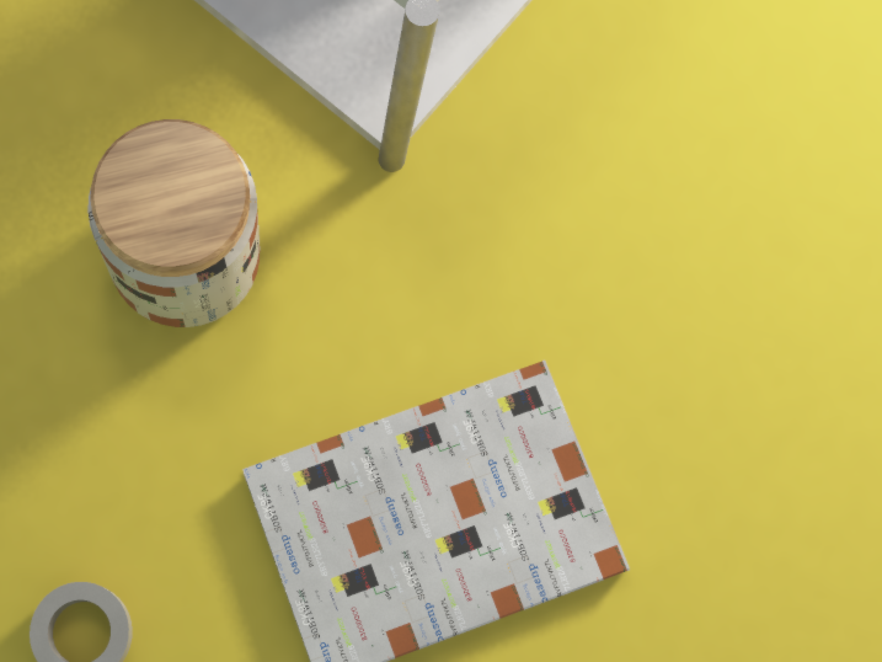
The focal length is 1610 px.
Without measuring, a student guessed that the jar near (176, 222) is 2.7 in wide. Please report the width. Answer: I'd say 3.2 in.
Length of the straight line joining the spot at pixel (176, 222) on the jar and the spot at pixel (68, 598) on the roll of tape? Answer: About 8.1 in, straight-line.
